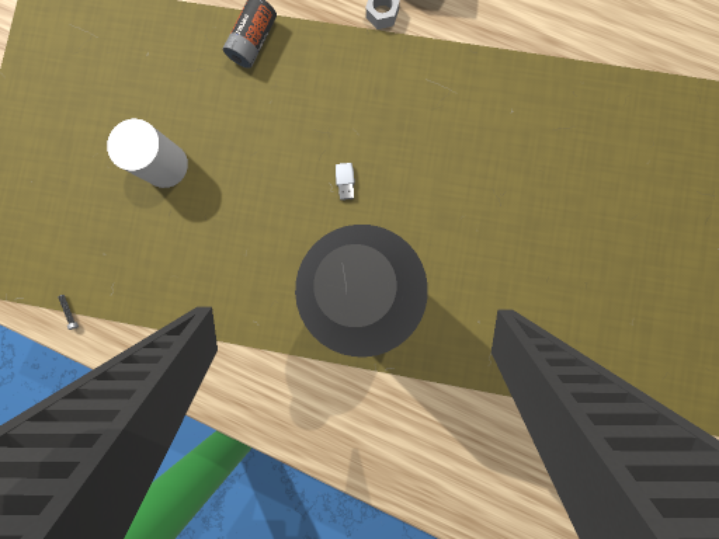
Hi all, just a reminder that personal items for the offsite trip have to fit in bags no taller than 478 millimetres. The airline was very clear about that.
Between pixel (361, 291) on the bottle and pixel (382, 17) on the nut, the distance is 302 millimetres.
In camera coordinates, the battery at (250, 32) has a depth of 352 millimetres.
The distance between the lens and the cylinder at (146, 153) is 322 millimetres.
